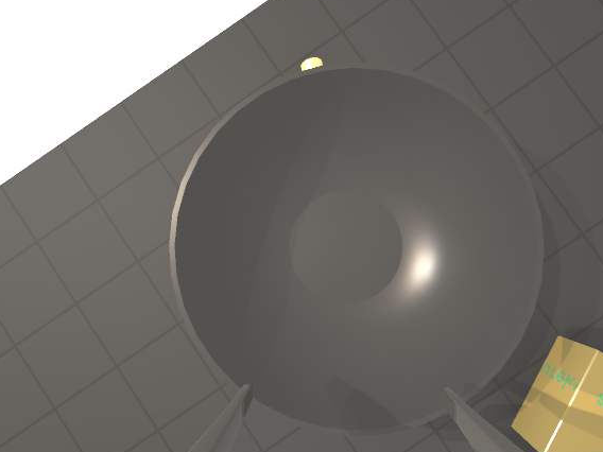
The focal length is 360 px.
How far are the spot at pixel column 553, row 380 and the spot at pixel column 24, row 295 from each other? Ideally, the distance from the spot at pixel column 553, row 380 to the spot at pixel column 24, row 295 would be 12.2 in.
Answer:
14.8 in
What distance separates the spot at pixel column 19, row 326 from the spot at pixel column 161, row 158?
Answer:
6.4 in
